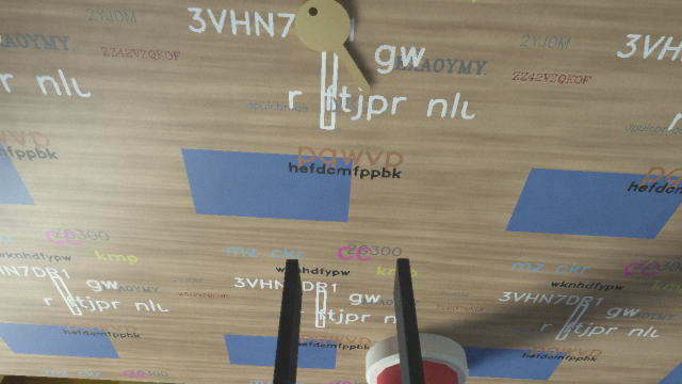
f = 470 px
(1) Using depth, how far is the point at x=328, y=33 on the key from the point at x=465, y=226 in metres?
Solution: 0.158 m
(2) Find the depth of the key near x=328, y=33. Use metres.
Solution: 0.218 m
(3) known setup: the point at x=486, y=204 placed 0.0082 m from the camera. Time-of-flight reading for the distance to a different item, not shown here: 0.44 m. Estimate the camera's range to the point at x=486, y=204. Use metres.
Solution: 0.0082 m can't be right. It looks like about 0.294 m.
